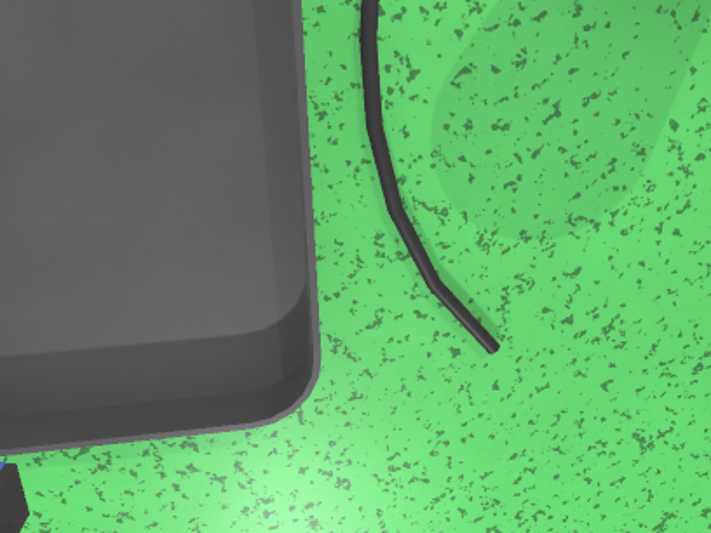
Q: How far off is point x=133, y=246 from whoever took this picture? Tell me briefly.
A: Estimated at 249 mm.
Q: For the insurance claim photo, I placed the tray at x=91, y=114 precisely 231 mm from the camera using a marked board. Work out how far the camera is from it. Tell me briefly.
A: Using the given value, 231 mm.
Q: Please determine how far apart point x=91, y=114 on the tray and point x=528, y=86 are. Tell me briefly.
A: 135 mm
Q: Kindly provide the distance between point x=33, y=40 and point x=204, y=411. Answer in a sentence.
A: I get 128 mm.
